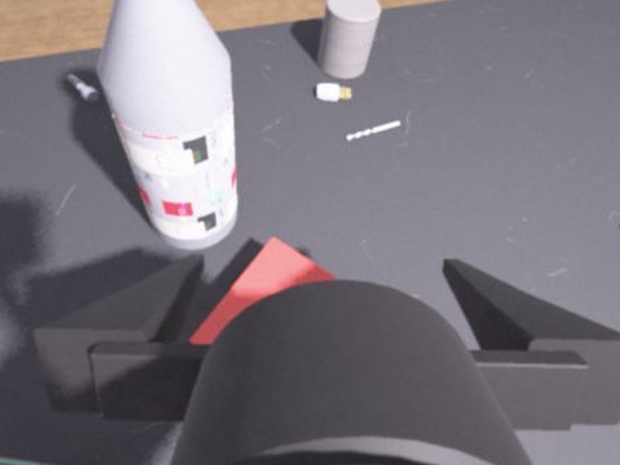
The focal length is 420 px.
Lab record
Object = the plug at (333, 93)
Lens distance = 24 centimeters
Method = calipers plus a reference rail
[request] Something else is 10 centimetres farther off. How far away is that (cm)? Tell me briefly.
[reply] That would be 34 centimetres.
